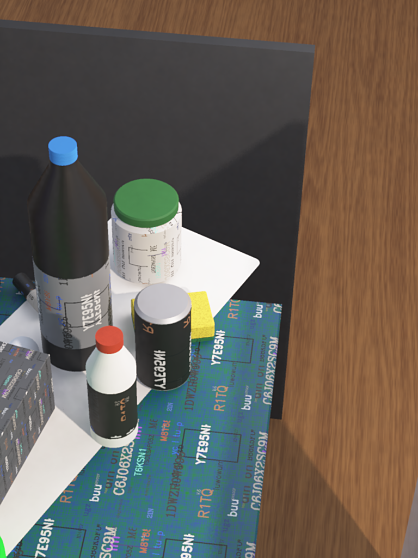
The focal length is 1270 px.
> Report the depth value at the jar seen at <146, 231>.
1.58 metres
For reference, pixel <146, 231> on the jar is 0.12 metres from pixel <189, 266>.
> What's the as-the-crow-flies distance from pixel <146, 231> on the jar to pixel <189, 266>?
0.12 metres
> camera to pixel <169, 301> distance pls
1.51 metres
